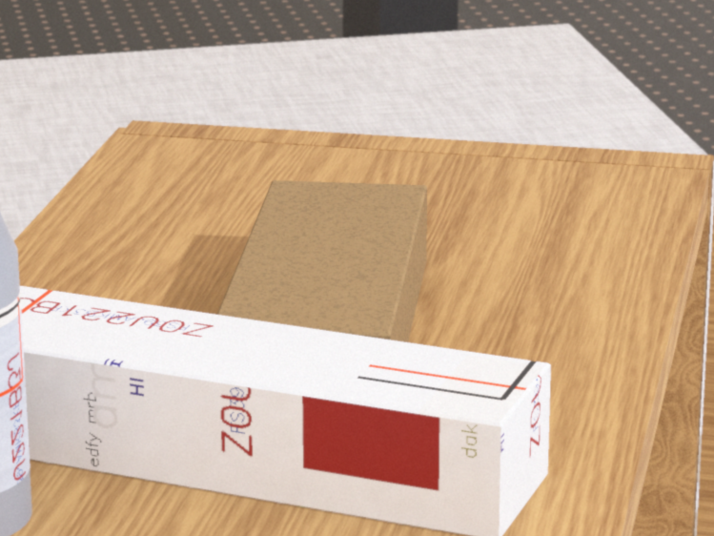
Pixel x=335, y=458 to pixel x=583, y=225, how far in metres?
0.264 m.
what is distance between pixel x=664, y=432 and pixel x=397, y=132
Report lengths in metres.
0.793 m.
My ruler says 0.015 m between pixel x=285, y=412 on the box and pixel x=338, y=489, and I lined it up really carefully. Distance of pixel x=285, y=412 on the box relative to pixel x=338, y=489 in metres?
0.015 m.
